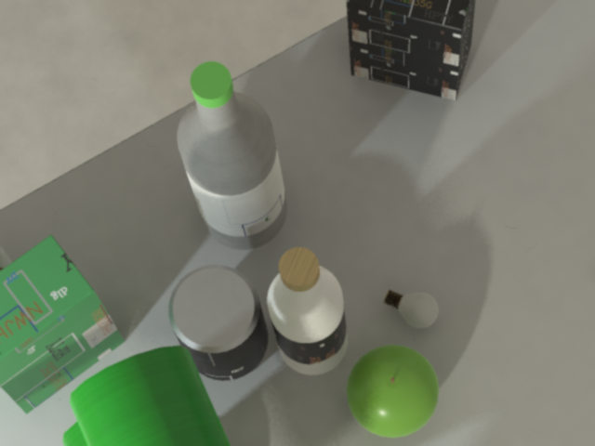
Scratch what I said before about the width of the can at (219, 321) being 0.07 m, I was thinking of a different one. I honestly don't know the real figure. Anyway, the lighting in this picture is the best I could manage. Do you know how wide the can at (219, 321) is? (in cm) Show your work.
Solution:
Distance from the camera ≈ 146.4 cm
Opposite edges: (177, 336), (261, 308)
Span in the image = √((261 - 177)² + (336 - 308)²) = 89 px
Focal length ≈ 1820 px
Actual span = distance from the camera × span in the image / focal length = 146.4 × 89 / 1820 = 7.2 cm
